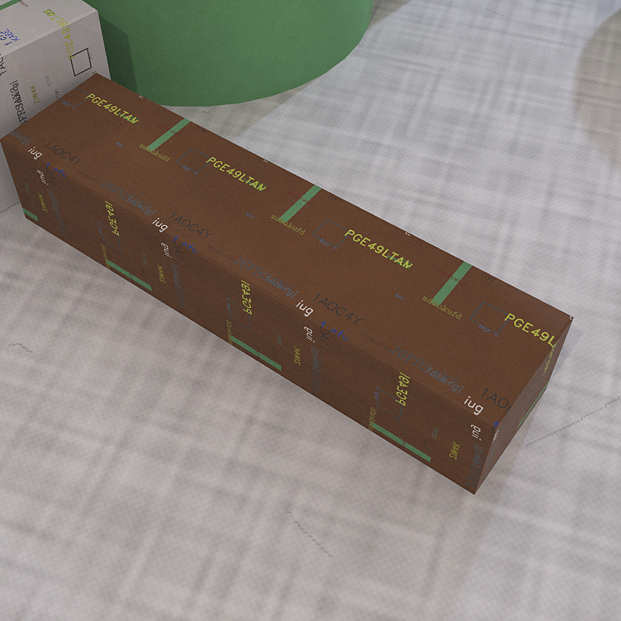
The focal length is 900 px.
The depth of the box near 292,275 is 27.3 cm.
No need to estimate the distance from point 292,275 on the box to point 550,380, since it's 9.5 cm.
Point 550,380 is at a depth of 29.8 cm.
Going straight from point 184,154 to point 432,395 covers 12.3 cm.
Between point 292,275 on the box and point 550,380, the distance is 9.5 cm.
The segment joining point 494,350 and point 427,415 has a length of 2.6 cm.
